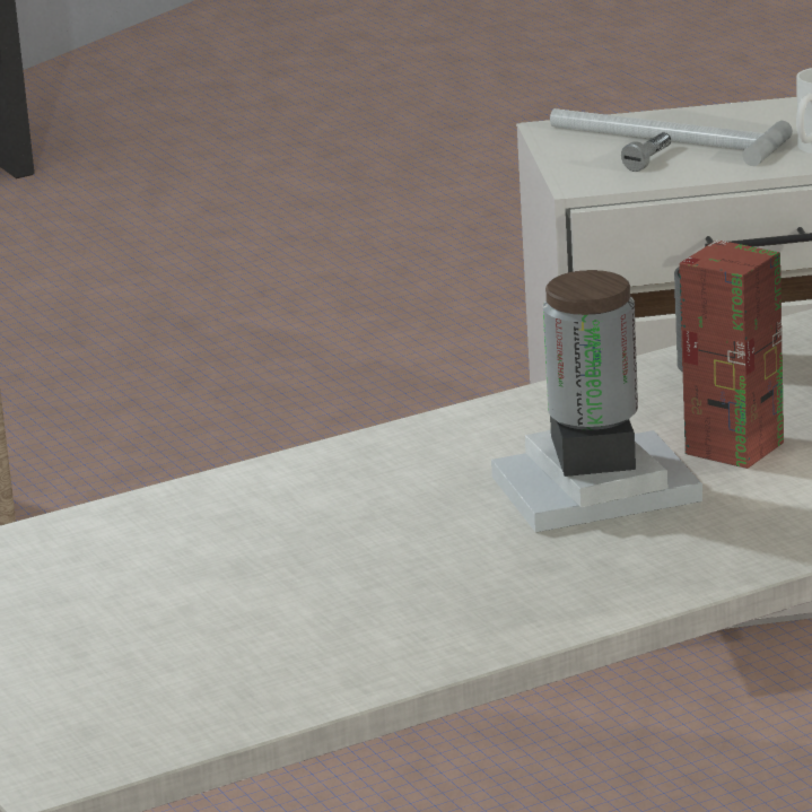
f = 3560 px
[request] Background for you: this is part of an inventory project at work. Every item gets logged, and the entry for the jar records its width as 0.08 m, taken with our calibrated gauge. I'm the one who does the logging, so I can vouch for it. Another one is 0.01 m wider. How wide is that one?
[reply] 0.09 m.
